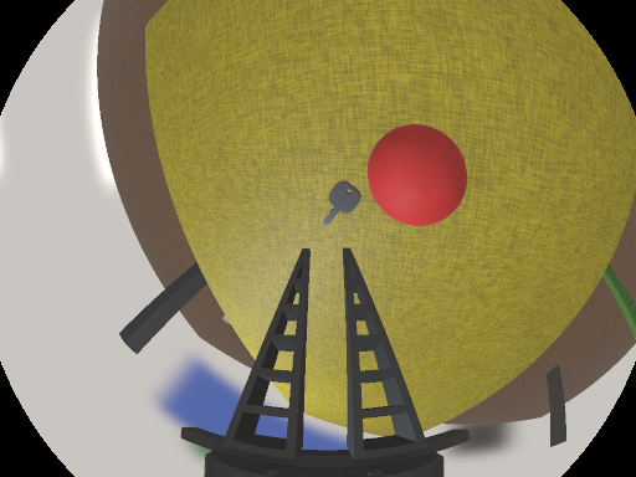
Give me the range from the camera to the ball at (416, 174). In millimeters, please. 80 millimeters.
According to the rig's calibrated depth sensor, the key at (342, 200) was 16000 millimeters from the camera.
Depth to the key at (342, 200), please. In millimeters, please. It looks closer to 160 millimeters, so I'd double-check that 16000 millimeters.
